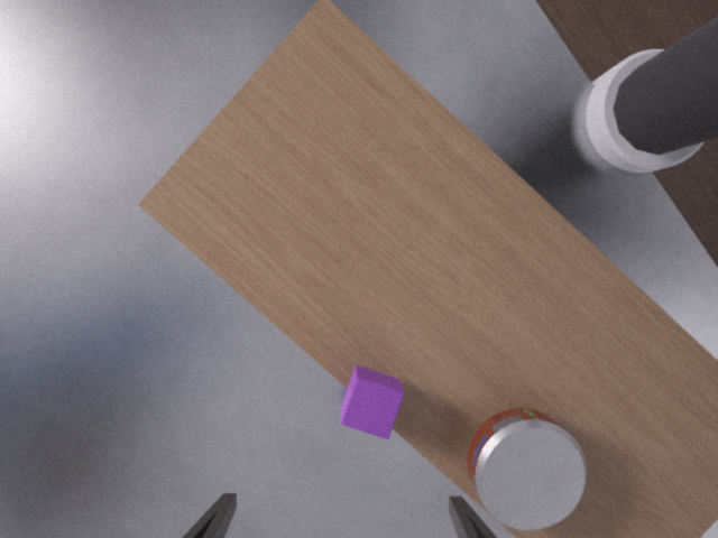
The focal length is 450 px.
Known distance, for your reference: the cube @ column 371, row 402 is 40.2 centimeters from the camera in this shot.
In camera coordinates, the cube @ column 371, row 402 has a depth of 40.2 centimeters.
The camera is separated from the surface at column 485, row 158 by 44 centimeters.
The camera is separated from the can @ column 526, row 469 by 41 centimeters.
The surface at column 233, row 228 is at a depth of 43.8 centimeters.
